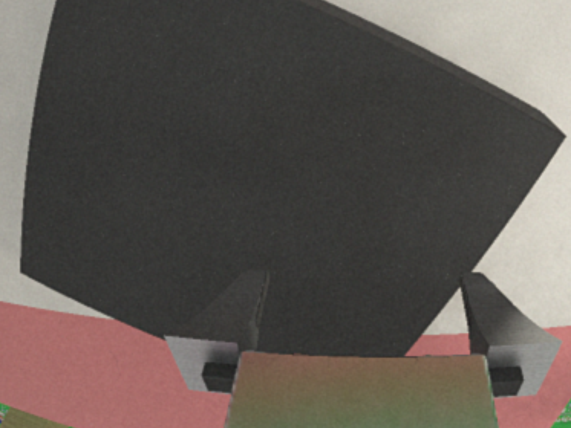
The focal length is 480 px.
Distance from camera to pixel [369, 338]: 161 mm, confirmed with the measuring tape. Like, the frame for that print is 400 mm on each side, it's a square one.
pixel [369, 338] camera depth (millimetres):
161
